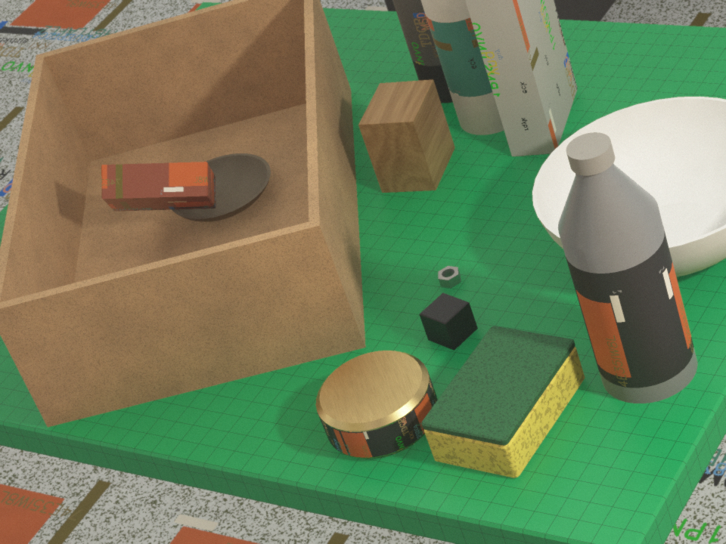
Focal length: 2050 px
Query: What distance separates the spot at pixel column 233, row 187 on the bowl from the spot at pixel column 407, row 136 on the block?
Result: 0.19 m
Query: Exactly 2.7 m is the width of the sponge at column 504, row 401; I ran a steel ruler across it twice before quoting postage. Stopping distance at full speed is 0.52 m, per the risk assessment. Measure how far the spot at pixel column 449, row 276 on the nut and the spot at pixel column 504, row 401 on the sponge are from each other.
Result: 0.2 m
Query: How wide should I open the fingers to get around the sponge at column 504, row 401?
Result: Roughly 0.08 m. The 2.7 m figure must have the wrong number or unit.
